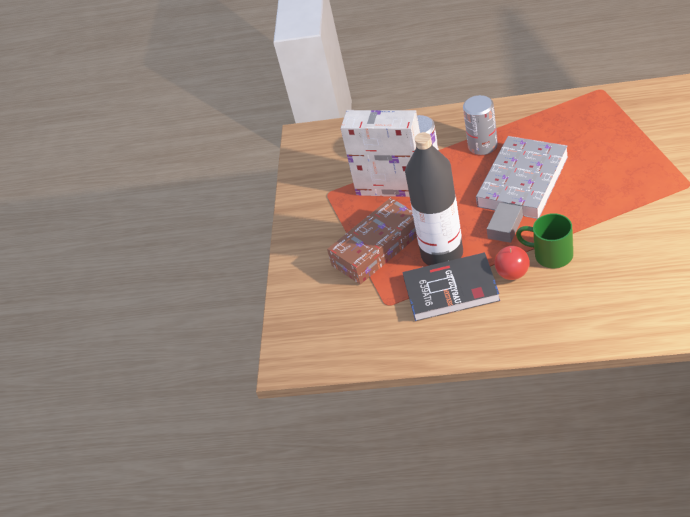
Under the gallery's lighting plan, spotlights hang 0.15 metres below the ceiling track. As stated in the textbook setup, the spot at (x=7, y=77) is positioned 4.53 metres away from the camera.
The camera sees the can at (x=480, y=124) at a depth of 2.32 metres.
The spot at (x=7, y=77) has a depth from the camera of 4.53 metres.
